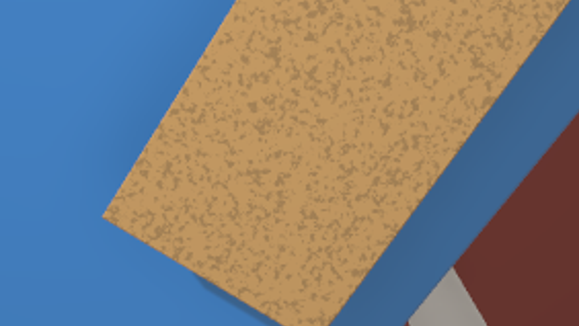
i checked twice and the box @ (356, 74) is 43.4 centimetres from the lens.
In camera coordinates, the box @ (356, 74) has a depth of 43.4 centimetres.
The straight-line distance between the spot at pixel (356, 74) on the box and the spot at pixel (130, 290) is 22 centimetres.
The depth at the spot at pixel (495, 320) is 172.6 centimetres.
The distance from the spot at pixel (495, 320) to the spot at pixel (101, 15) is 142.1 centimetres.
